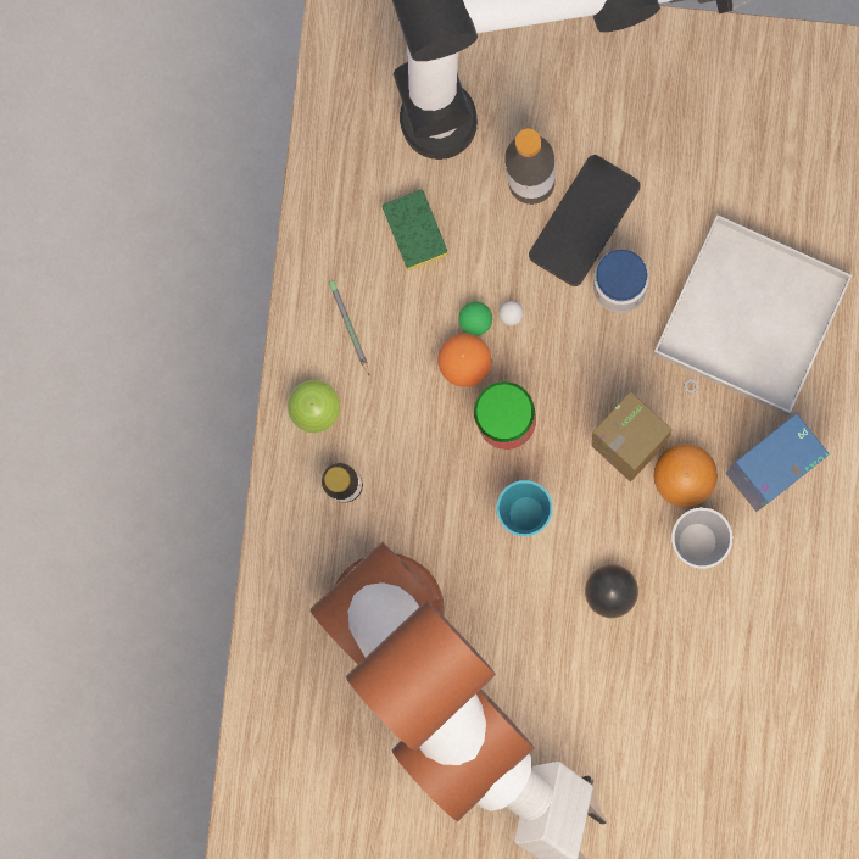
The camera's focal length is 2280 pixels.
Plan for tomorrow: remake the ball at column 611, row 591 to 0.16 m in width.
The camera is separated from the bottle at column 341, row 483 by 2.76 m.
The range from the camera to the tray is 2.88 m.
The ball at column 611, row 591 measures 0.06 m across.
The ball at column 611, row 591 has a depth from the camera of 2.78 m.
